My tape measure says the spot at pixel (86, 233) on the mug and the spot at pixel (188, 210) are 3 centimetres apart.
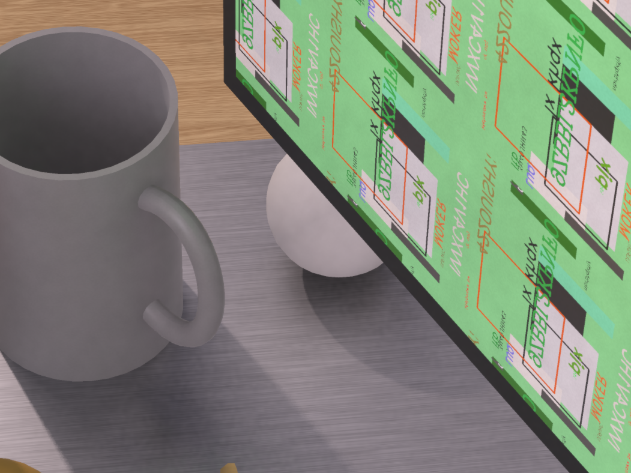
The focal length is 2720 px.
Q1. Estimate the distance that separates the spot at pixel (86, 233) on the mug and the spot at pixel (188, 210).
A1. It comes to 3 centimetres.

